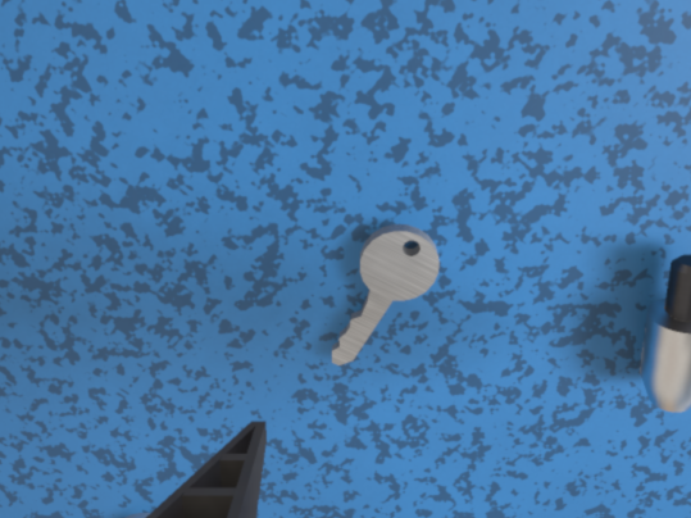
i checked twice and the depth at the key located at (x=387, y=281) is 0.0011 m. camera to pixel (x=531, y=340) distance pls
Depth: 0.171 m.
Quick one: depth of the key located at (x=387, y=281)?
That 0.0011 m doesn't fit this picture. I'd estimate 0.161 m.
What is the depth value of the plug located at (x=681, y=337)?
The plug located at (x=681, y=337) sits about 0.152 m away.
